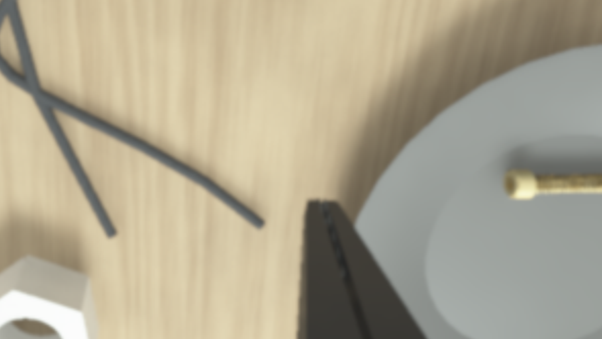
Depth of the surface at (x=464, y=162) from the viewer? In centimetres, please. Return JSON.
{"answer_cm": 20.4}
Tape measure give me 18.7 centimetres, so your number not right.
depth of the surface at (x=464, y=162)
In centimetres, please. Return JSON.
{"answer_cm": 18.7}
